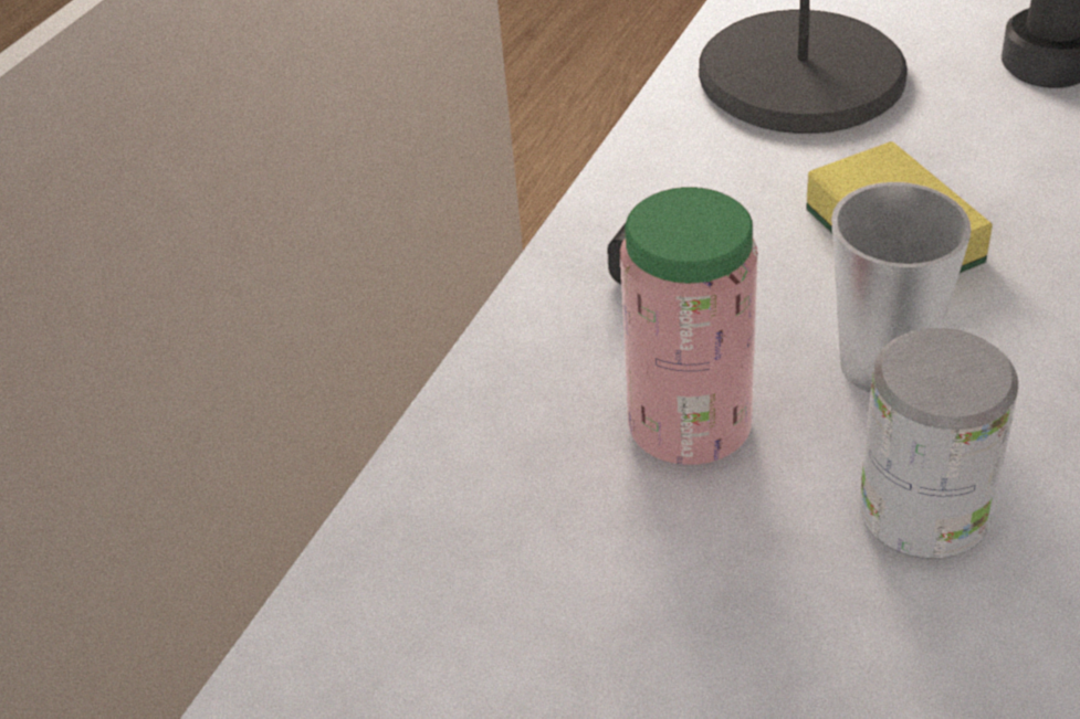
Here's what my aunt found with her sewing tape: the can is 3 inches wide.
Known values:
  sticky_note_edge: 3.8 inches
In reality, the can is 3 inches wide.
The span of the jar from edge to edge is 3 inches.
